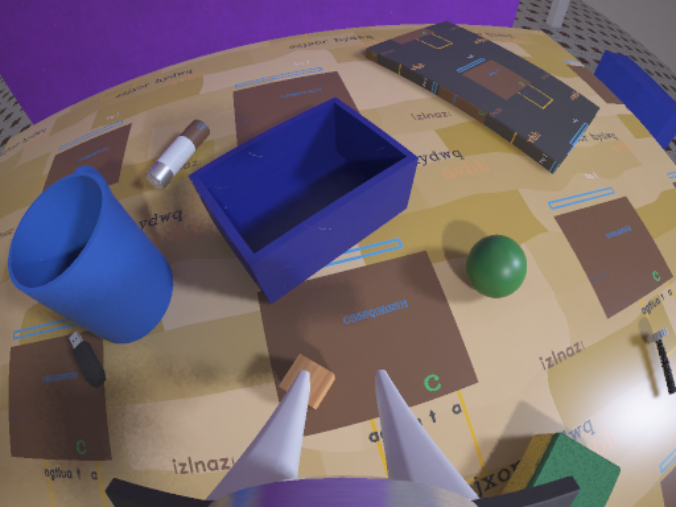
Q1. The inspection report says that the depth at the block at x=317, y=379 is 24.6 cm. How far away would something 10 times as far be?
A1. 246 cm

